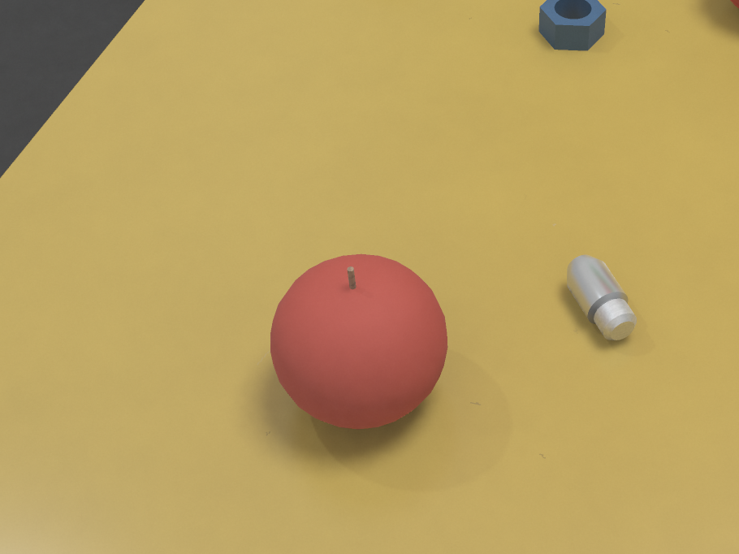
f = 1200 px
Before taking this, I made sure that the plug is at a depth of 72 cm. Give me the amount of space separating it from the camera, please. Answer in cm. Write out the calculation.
Distance = 72.0 cm (as stated)
No estimate is needed, so the answer is 72.0 cm.
